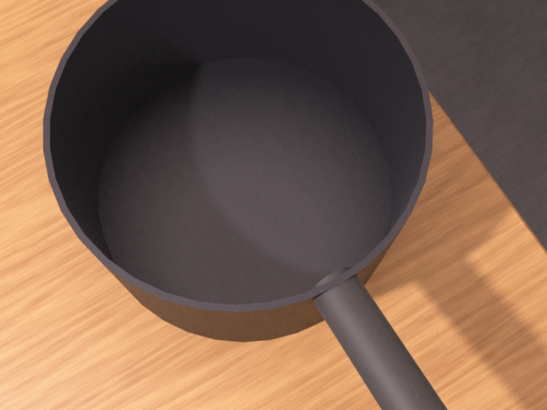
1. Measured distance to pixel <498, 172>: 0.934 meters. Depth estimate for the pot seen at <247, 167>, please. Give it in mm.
Seen from the camera, the pot seen at <247, 167> lies at a depth of 355 mm.
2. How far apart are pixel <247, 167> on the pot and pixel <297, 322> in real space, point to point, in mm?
Measured in 3D, the distance from pixel <247, 167> on the pot to pixel <297, 322> is 81 mm.
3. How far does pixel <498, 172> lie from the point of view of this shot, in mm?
The range from the camera to pixel <498, 172> is 934 mm.
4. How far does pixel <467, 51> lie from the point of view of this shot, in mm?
The distance between the lens and pixel <467, 51> is 983 mm.
